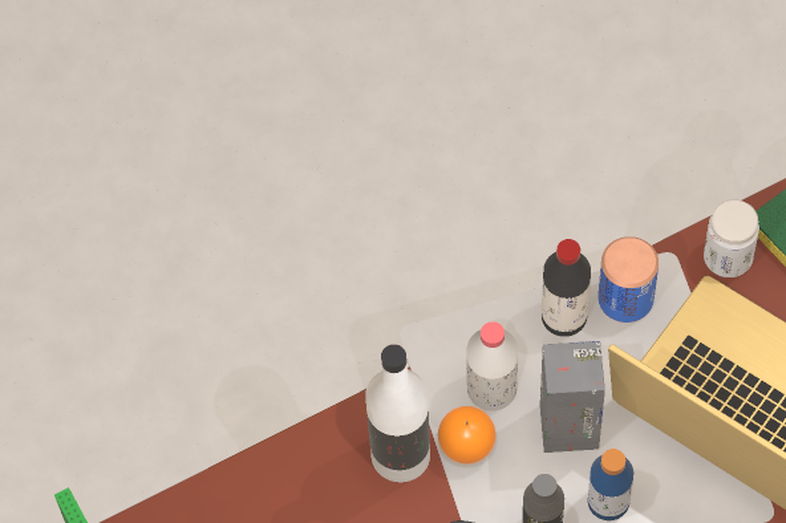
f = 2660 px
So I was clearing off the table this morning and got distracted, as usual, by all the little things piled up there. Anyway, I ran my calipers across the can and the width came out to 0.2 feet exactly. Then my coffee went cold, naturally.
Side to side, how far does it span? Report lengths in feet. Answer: 0.2
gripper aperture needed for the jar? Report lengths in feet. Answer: 0.2
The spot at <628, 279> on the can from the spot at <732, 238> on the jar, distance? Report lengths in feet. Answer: 0.4
